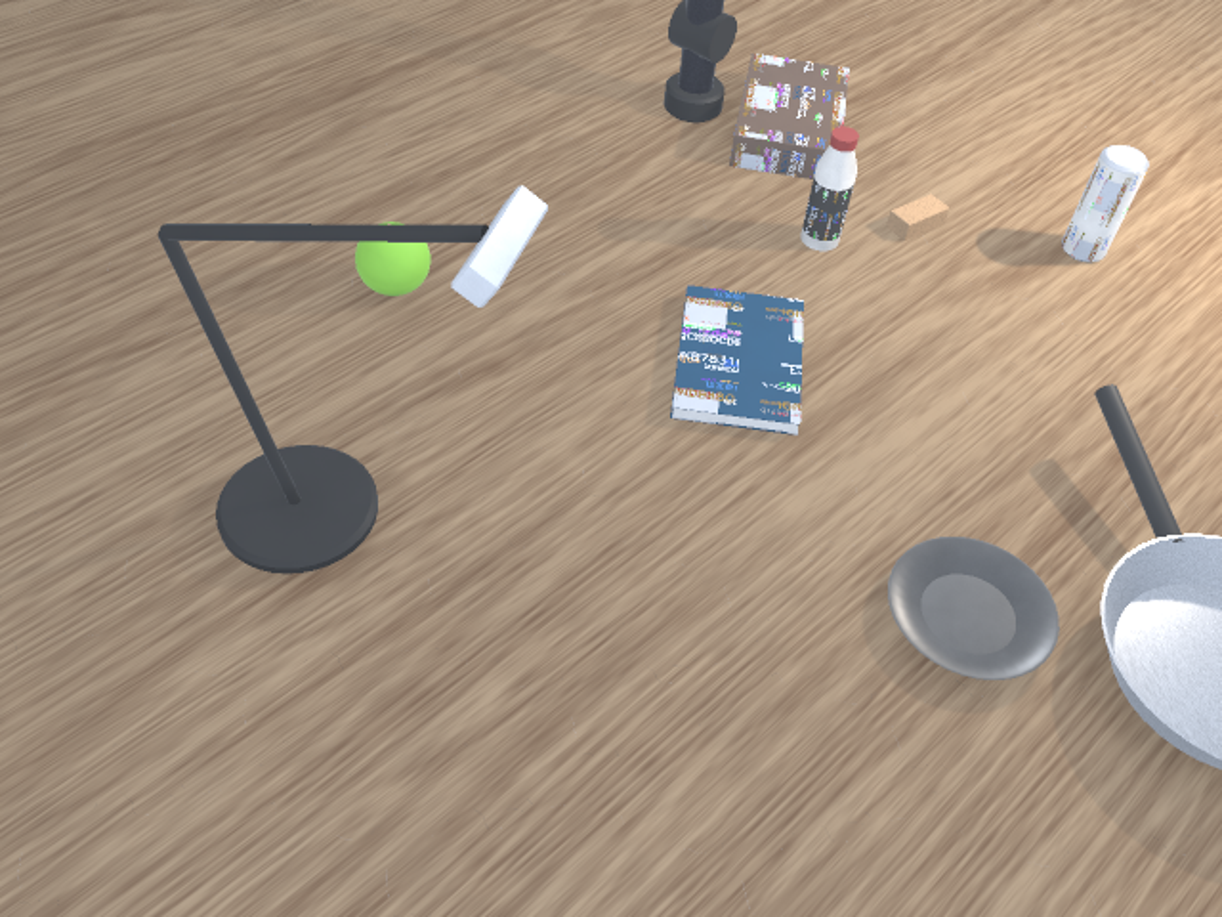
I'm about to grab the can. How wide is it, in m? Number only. 0.051
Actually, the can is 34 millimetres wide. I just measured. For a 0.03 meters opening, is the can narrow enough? no
